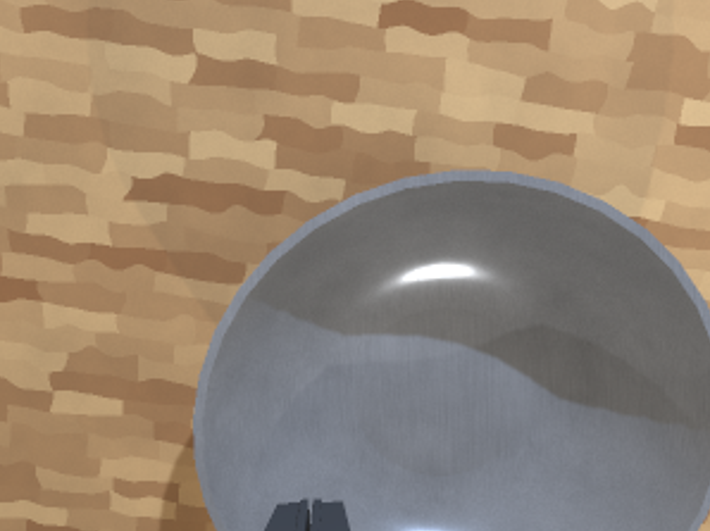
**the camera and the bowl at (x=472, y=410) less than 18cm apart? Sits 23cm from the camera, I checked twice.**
no

